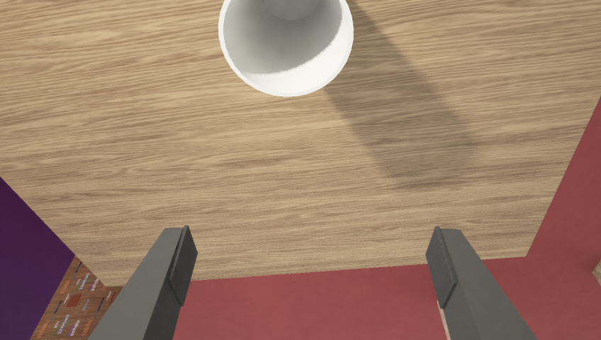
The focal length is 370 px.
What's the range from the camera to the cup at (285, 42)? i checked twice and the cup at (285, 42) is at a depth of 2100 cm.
It looks closer to 30.5 cm, so I'd double-check that 2100 cm.
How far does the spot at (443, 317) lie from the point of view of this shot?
Around 222.1 cm
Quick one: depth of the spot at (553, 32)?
Around 33.9 cm
